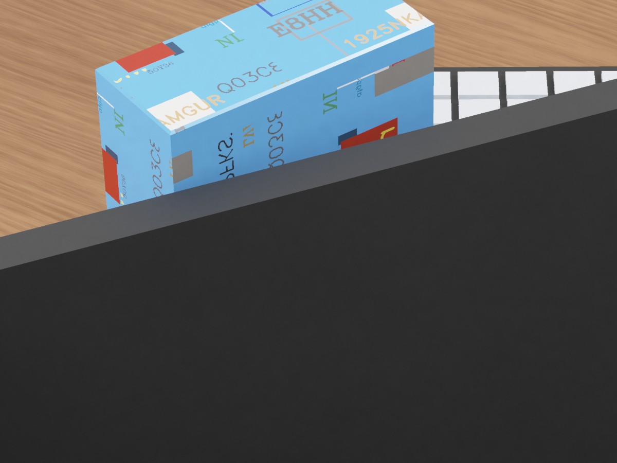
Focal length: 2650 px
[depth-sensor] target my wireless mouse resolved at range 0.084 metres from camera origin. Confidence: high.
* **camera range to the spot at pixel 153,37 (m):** 1.105
